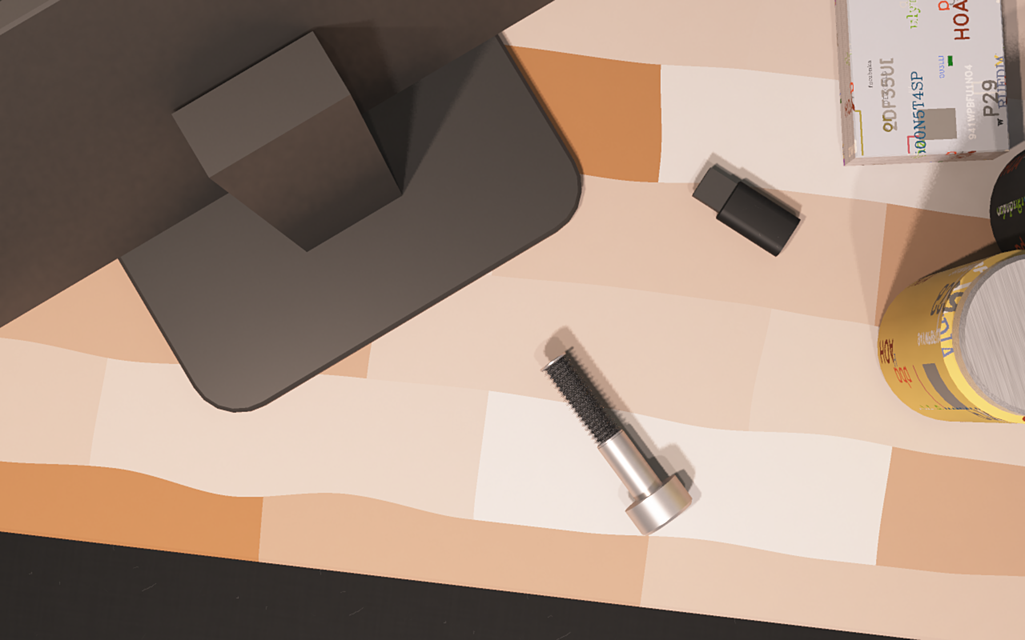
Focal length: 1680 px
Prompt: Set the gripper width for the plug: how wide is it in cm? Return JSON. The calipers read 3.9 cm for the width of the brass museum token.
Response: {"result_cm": 2.2}

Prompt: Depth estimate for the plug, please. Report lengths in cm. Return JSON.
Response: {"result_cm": 82.8}

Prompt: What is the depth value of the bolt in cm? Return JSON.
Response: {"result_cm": 81.3}

